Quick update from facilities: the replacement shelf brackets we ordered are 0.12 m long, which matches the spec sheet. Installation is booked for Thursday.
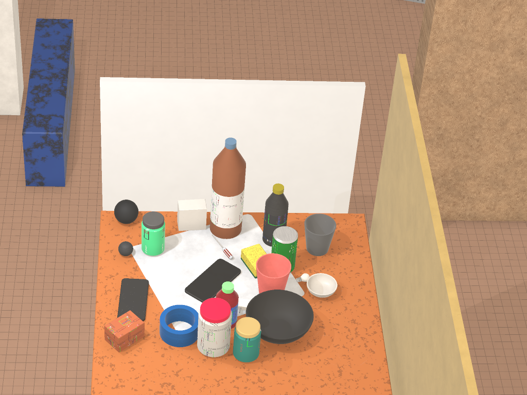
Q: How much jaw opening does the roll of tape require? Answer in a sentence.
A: For the roll of tape, the width is 0.1 m.
